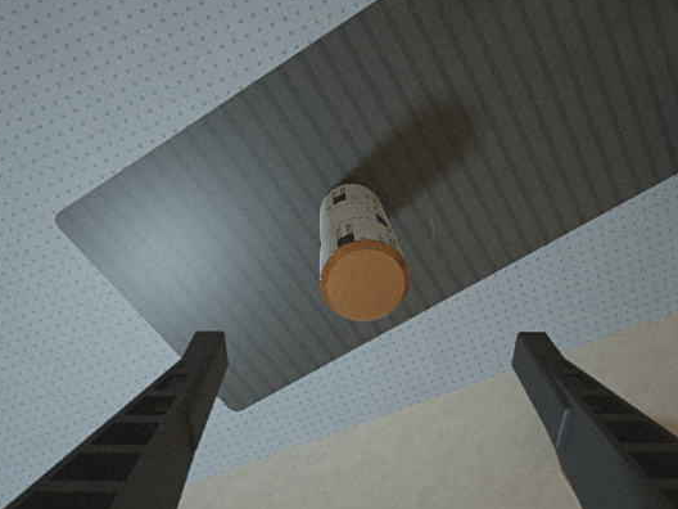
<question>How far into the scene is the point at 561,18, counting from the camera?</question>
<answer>about 32 cm</answer>
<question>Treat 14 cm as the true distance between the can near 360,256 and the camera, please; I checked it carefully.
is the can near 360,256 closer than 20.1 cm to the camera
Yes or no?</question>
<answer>yes</answer>
